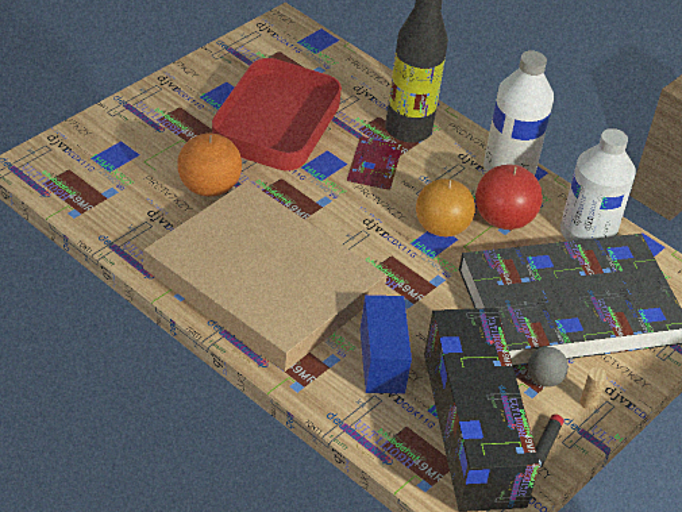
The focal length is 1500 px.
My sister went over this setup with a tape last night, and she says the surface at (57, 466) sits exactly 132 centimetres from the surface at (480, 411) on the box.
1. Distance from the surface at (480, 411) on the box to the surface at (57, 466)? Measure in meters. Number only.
1.32
